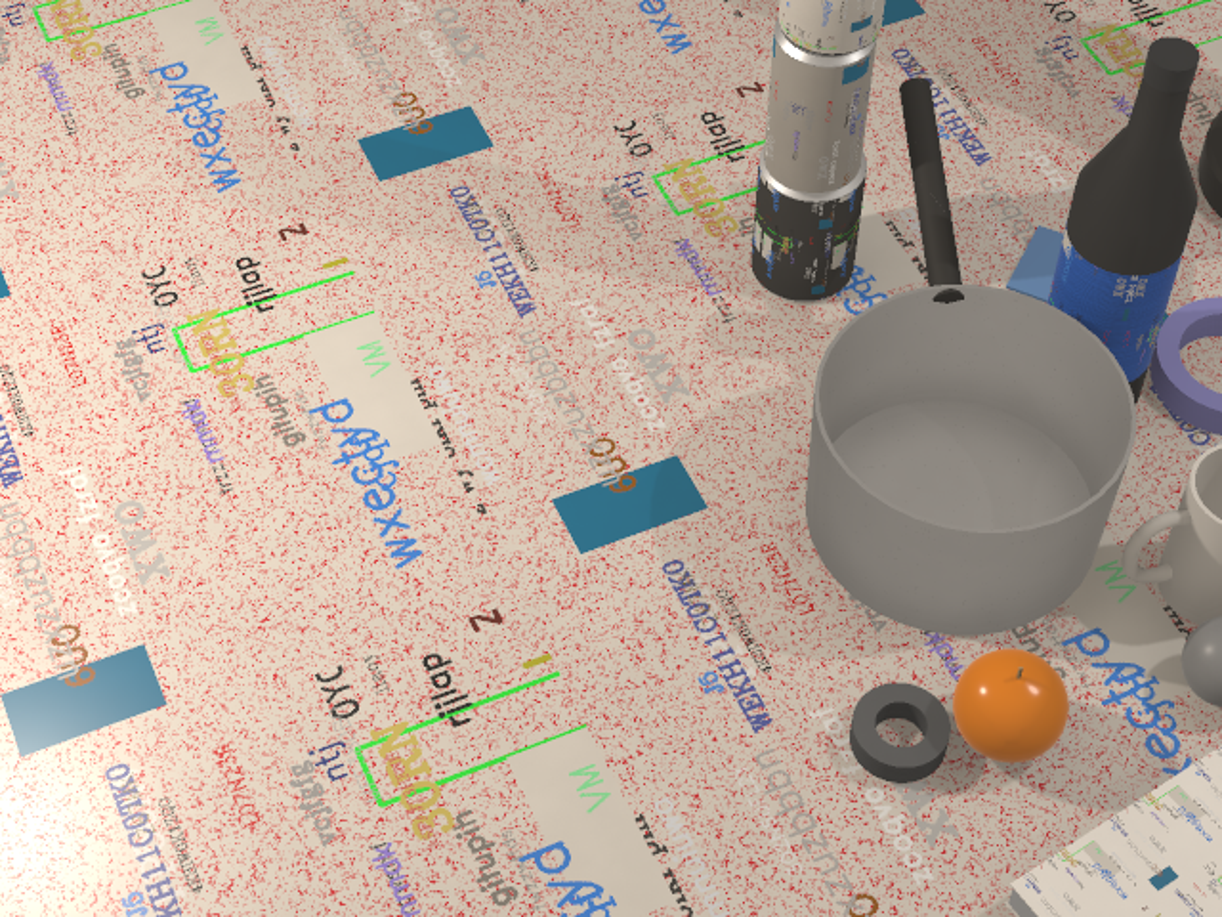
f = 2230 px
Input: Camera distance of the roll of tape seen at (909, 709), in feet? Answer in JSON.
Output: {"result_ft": 4.5}
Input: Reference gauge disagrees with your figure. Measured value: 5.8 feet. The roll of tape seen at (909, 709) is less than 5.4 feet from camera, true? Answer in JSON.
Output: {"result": false}
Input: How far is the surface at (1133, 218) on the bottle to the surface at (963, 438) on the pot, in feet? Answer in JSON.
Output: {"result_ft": 0.9}
